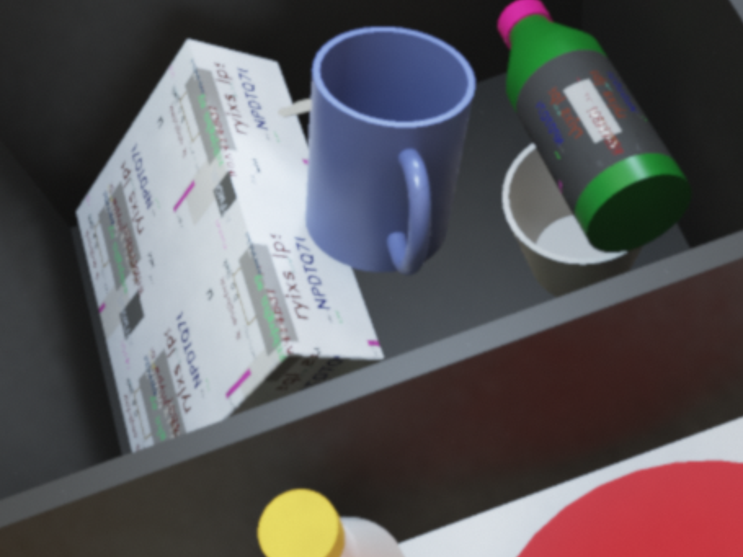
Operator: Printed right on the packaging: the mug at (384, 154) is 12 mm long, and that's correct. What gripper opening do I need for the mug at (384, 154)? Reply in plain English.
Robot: I'd put it at 7.3 centimetres.
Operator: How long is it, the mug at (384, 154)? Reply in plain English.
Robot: That 12 mm doesn't fit this picture. I'd estimate 12.1 centimetres.
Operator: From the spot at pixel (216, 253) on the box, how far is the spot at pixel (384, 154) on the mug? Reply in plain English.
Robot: My estimate is 12.1 centimetres.
